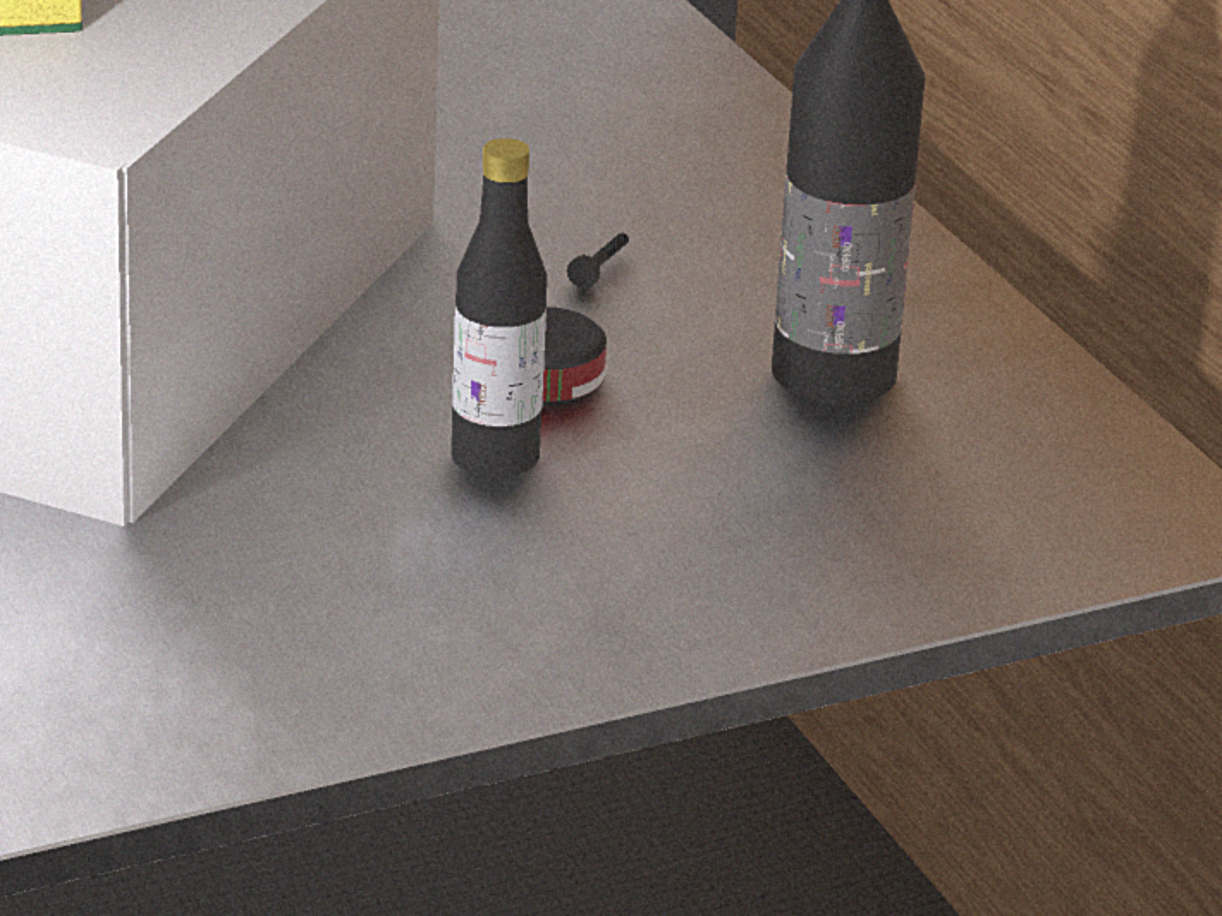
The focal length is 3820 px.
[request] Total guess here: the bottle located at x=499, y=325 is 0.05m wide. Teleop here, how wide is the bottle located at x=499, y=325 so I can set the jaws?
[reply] 0.06m
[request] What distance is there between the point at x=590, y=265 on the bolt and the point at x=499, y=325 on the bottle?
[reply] 0.29m
